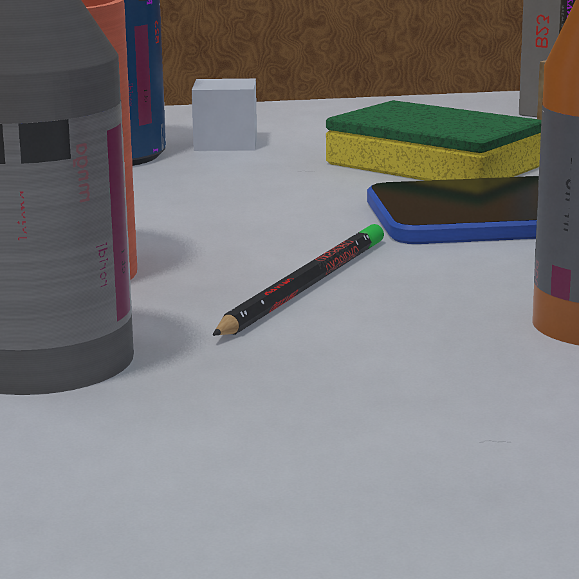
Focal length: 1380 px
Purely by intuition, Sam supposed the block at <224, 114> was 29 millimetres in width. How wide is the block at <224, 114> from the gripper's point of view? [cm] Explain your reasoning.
Distance: about 74.0 cm
Edge pixels: (192, 115), (256, 114)
Size in pixels = sqrt((256 - 192)^2 + (115 - 114)^2) = 64 px
Physical size = distance * size in pixels / focal length = 74.0 * 64 / 1380 = 3.4 cm
